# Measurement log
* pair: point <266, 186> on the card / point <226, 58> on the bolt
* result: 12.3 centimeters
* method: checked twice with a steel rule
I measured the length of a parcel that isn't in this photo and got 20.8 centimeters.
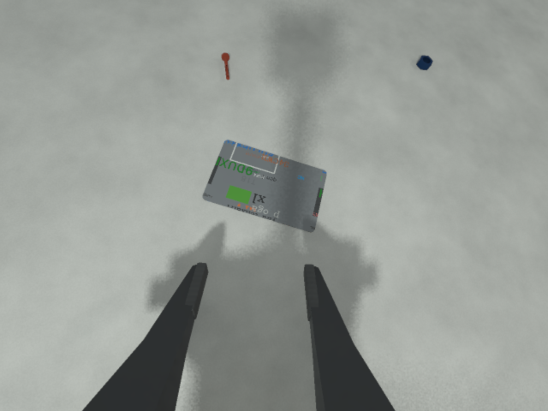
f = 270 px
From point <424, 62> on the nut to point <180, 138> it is 24.7 centimeters.
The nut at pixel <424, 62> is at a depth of 26.5 centimeters.
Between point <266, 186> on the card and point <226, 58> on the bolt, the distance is 12.3 centimeters.
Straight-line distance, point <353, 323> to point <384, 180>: 11.4 centimeters.
